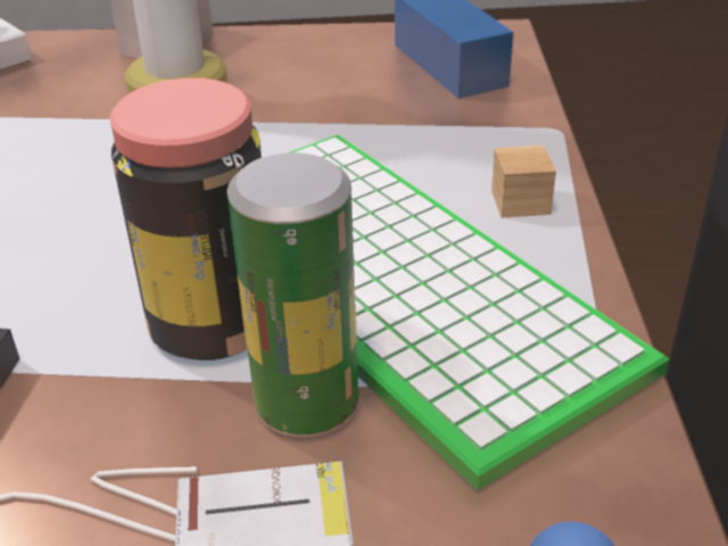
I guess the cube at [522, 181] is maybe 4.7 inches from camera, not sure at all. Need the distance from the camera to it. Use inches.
23.5 inches.
